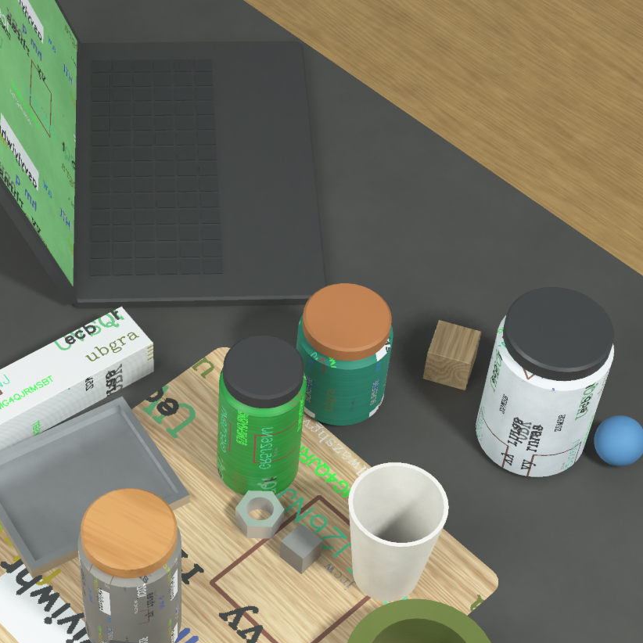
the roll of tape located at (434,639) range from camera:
122.1 centimetres
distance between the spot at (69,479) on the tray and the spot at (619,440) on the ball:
42.6 centimetres
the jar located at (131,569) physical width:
6.7 centimetres
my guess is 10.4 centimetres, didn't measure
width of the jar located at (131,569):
6.7 centimetres
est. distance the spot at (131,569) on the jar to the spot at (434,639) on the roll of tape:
24 centimetres
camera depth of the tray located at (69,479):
131.7 centimetres
